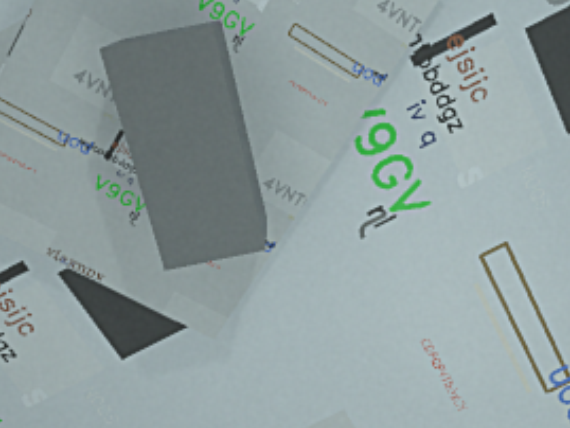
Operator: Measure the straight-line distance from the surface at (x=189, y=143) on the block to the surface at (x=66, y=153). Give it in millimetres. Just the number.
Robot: 59
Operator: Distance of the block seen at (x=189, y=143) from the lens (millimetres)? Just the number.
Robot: 196
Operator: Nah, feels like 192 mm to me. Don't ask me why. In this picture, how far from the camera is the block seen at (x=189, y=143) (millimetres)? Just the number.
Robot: 196
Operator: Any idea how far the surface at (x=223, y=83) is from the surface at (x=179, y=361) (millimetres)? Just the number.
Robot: 138
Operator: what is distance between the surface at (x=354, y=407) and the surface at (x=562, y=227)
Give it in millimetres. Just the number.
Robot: 124
